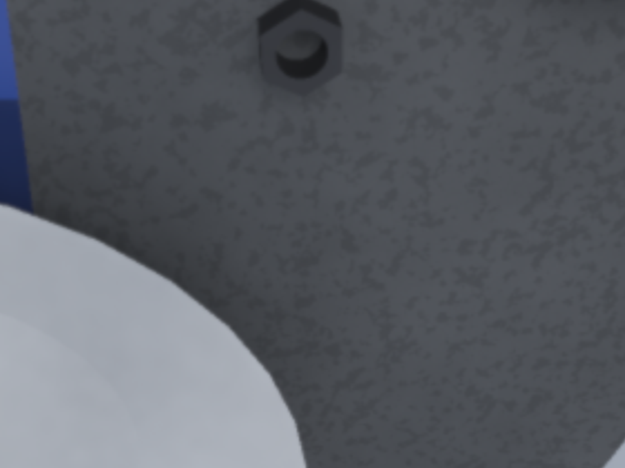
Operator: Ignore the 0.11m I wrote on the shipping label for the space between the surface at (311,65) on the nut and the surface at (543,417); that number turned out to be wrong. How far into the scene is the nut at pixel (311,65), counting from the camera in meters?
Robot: 0.193m
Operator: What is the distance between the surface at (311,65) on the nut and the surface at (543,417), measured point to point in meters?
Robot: 0.139m
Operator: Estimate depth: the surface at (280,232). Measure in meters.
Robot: 0.223m
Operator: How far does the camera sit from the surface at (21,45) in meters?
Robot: 0.187m
